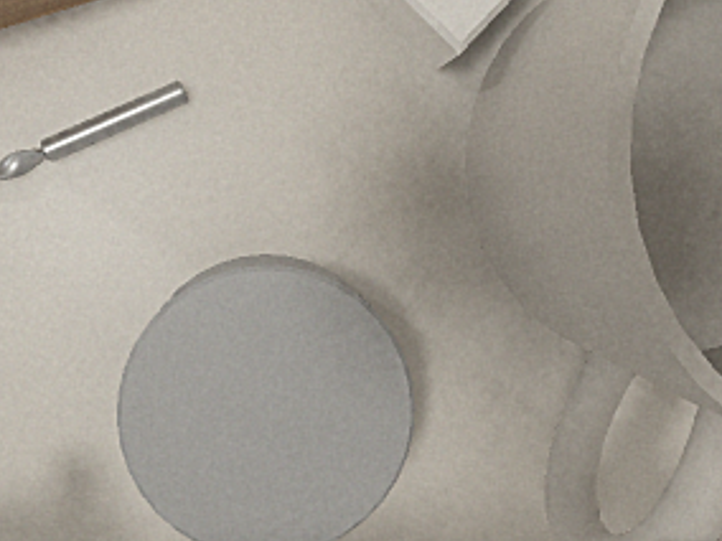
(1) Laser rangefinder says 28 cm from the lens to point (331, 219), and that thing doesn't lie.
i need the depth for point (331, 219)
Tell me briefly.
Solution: 28 cm.
